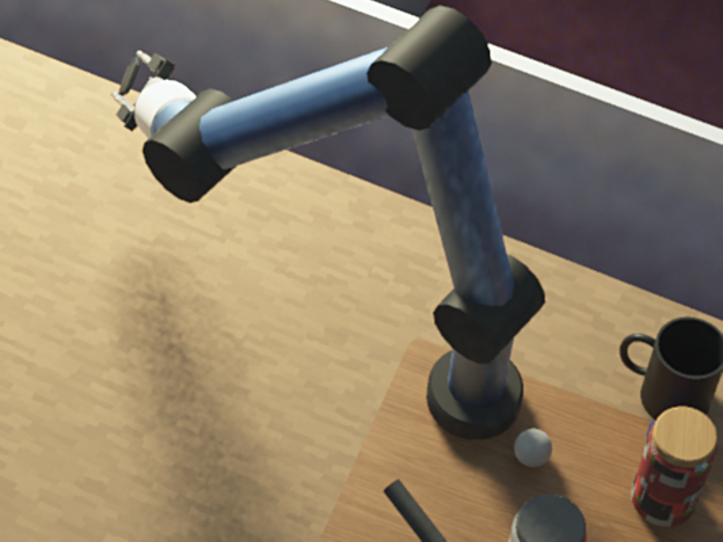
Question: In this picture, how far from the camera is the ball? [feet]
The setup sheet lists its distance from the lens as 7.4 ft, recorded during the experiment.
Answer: 7.4 ft from the camera.

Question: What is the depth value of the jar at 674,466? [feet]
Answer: That's 7 ft.

